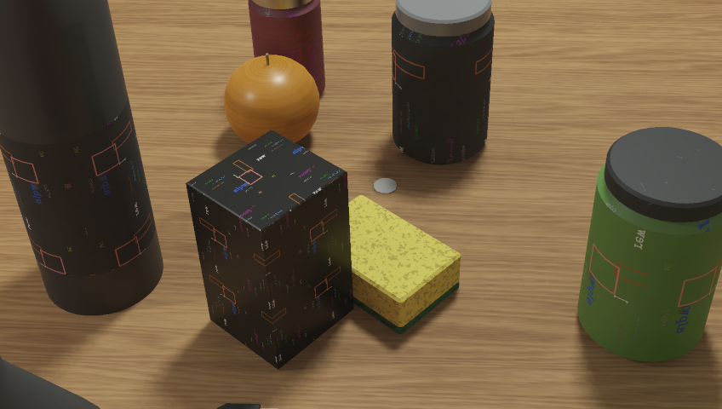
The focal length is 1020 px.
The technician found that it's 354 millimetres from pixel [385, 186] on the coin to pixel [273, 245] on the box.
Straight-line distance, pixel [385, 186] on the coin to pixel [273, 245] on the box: 354 millimetres.
